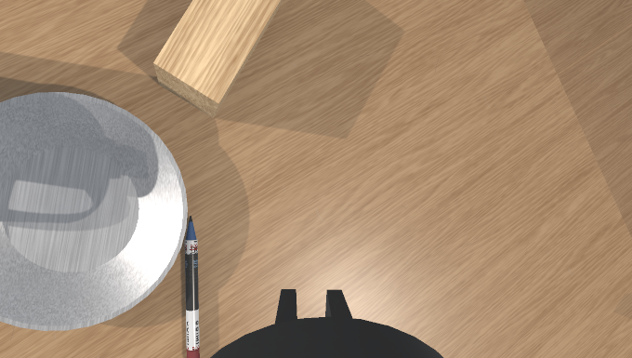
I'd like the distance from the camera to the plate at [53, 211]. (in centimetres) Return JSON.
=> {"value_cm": 24.1}
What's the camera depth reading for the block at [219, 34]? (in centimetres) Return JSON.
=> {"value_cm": 23.6}
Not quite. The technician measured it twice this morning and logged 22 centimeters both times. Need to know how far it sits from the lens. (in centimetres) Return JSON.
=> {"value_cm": 22}
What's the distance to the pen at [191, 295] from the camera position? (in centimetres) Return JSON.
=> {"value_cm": 24.6}
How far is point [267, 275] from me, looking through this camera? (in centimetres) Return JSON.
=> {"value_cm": 27.2}
